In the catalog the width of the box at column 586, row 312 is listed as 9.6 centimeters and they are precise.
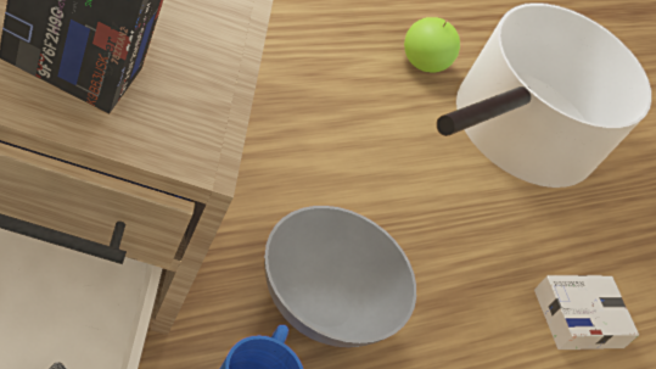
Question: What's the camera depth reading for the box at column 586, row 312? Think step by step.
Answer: Physical size = 9.6 cm (from the question)
Endpoints: (543, 312), (628, 312)
Apparent size = 628 - 543 = 85 px
Focal length: about 1010 px
Distance = focal length * physical size / apparent size = 1010 * 9.6 / 85 = 114.1 cm
